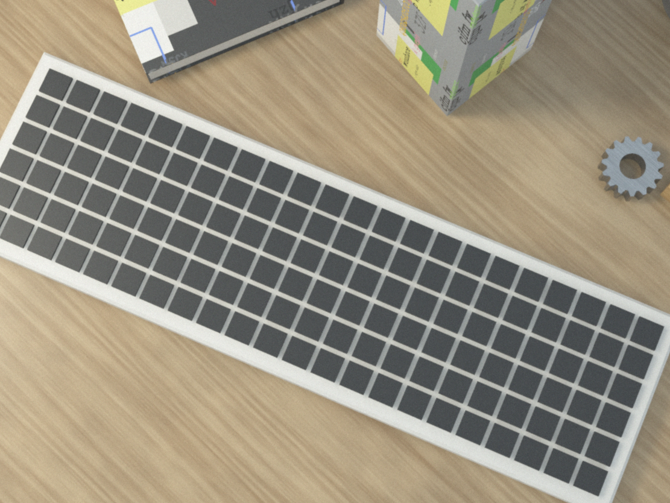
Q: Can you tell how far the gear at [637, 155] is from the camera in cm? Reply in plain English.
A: Looks like 85.5 cm.
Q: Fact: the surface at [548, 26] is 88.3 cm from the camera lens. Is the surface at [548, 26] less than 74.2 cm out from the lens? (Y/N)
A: N
